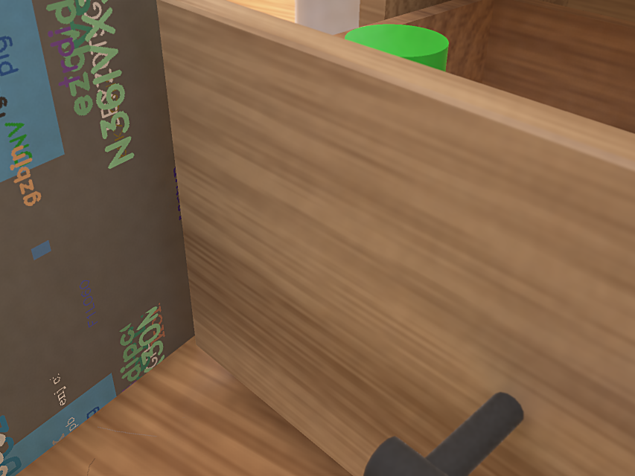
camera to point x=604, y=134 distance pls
Approximately 0.115 m.
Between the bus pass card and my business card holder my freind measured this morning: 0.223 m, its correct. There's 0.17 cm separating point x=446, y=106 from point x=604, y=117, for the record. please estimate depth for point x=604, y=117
Close to 0.27 m.
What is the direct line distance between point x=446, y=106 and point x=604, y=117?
Roughly 0.168 m. The 0.17 cm figure must have the wrong number or unit.
